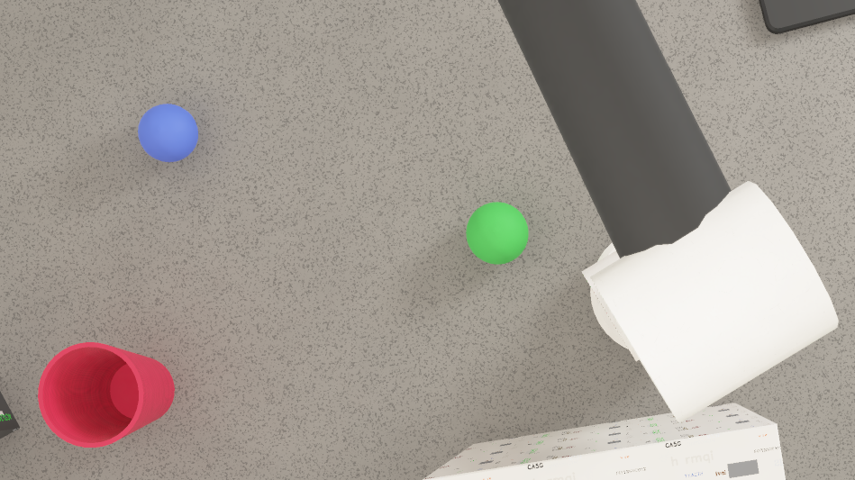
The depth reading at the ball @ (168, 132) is 100 centimeters.
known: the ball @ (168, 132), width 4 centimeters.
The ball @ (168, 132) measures 4 centimeters across.
